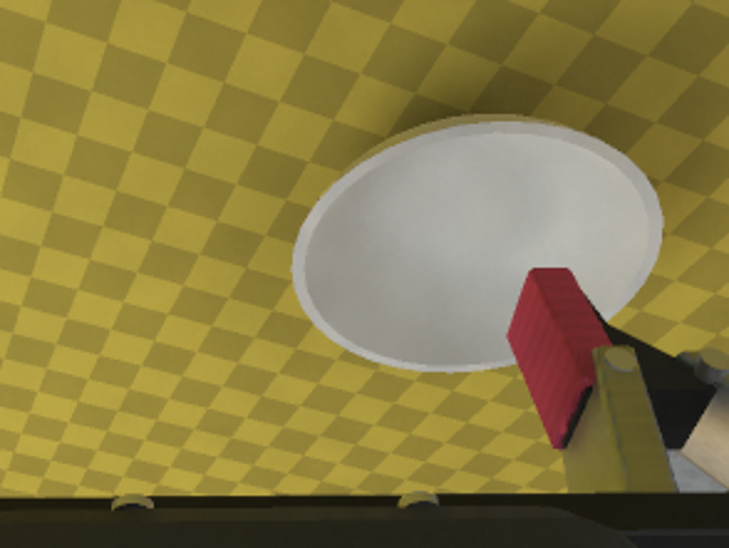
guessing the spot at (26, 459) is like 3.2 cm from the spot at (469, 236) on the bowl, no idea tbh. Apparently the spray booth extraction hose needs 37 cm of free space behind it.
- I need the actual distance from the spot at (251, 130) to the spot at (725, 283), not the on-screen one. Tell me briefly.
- 14.4 cm or so.
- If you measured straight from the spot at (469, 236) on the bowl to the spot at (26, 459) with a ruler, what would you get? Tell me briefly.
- That's roughly 19 cm.
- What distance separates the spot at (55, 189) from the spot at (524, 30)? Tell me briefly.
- About 12.1 cm apart.
